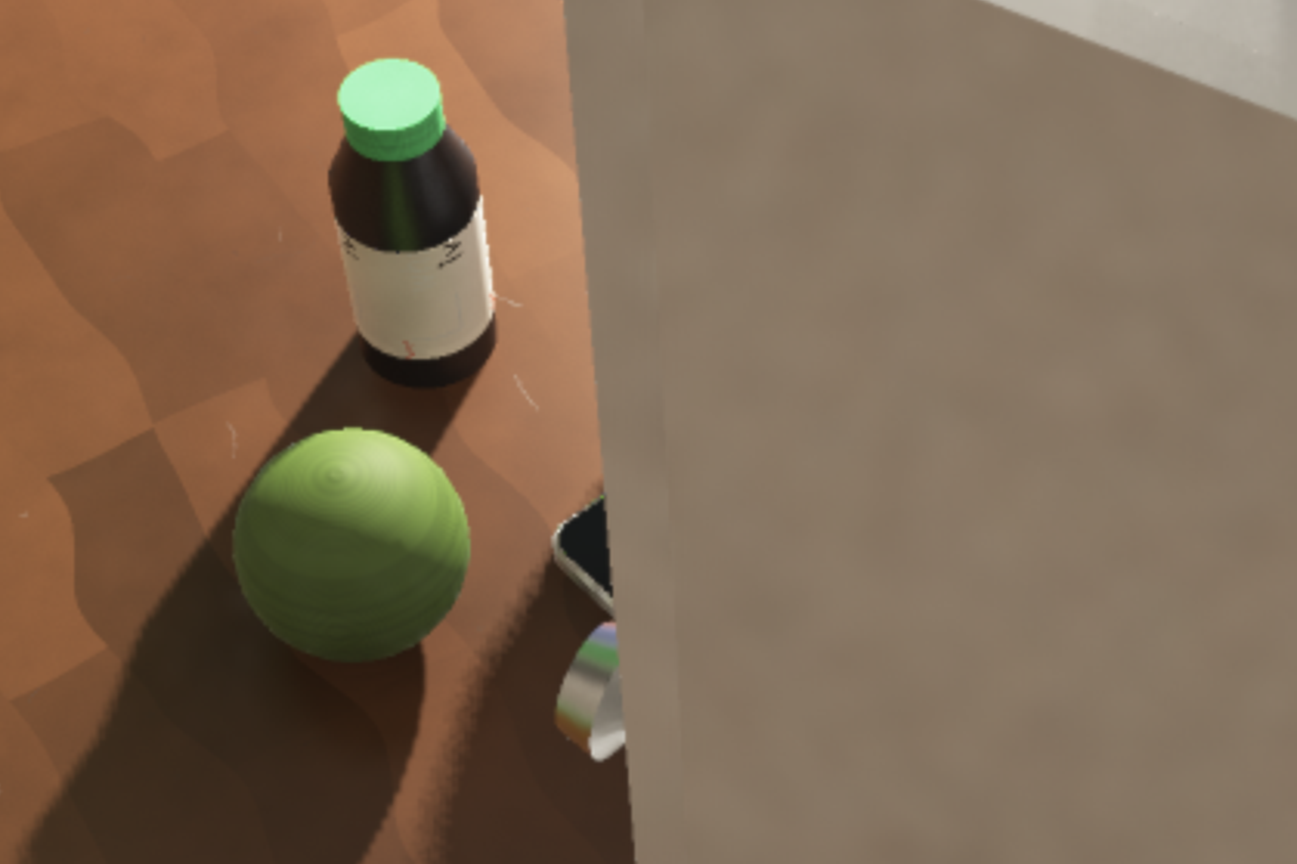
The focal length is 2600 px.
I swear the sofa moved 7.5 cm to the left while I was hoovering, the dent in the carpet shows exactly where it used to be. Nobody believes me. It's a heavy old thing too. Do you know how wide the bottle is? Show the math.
Depth ≈ 80.5 cm
Endpoints: (340, 235), (480, 211)
Size in pixels = √((480 − 340)² + (235 − 211)²) = 142 px
Actual size = depth × size in pixels / focal length = 80.5 × 142 / 2600 = 4.4 cm
